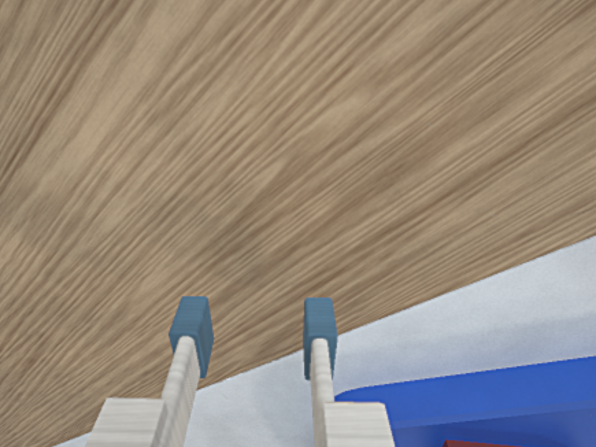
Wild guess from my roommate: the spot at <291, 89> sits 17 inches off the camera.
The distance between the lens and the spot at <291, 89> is 4 inches.
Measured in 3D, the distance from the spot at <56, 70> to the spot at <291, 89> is 2.7 inches.
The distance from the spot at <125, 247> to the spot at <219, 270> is 1.5 inches.
